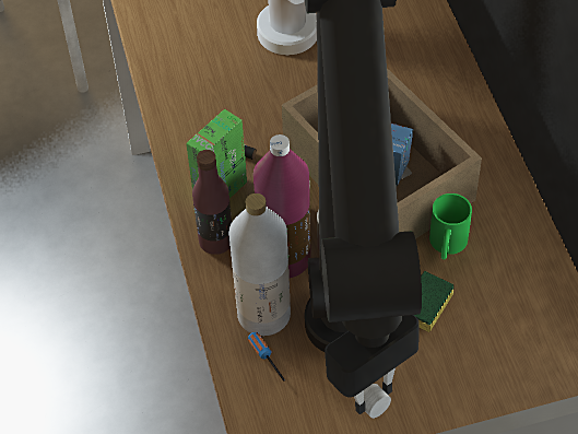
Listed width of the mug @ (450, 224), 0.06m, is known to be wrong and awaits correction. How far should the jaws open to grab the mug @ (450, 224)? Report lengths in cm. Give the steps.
Distance: about 223.9 cm
Edge pixels: (430, 224), (468, 228)
Size in pixels = sqrt((468 - 430)^2 + (228 - 224)^2) = 38 px
Focal length: about 1340 px
Actual size = distance * size in pixels / focal length = 223.9 * 38 / 1340 = 6.3 cm
